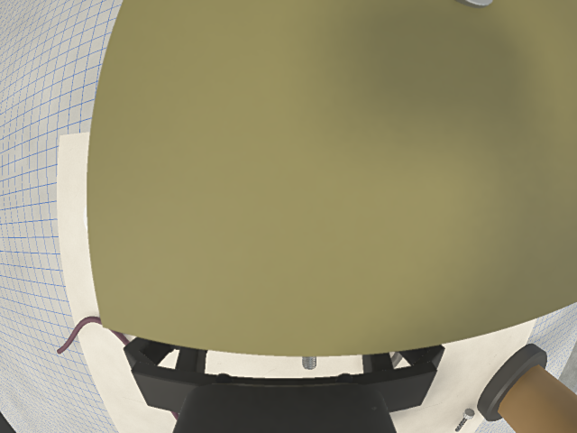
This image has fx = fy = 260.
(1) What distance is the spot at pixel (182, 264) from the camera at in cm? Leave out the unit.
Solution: 3.6
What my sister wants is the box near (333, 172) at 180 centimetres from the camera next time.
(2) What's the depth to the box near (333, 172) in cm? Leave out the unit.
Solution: 3.5
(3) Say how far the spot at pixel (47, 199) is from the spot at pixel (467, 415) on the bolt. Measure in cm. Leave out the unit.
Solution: 37.6
